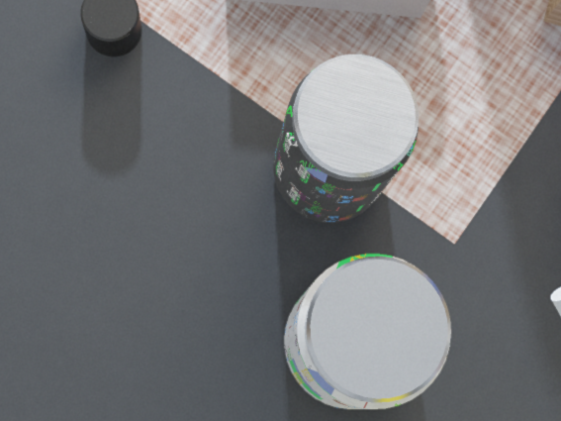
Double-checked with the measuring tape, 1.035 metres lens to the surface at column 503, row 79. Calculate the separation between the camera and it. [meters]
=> 1.035 metres
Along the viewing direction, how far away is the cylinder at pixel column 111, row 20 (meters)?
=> 0.976 metres
